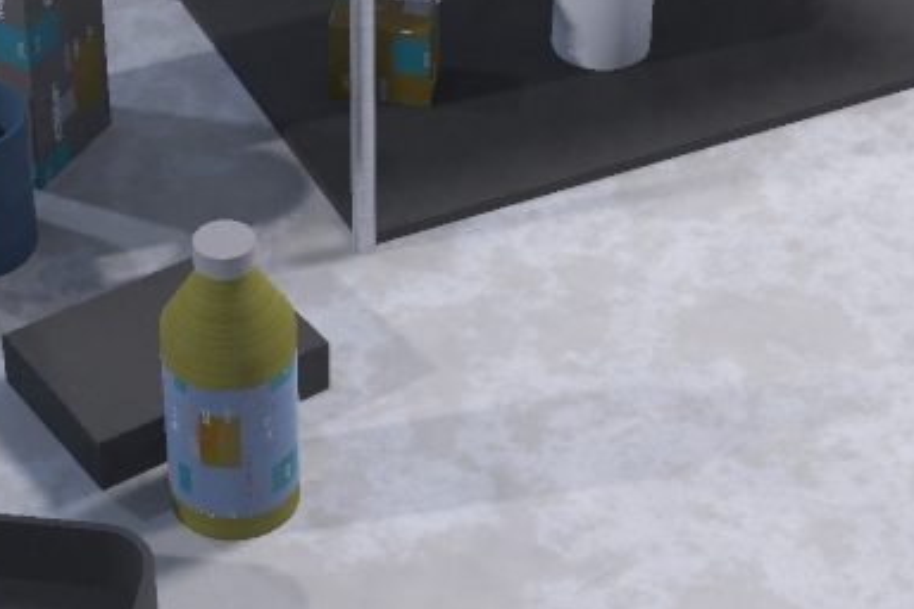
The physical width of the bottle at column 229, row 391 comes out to 0.06 m.
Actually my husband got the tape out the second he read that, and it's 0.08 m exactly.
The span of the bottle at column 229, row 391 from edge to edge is 0.08 m.
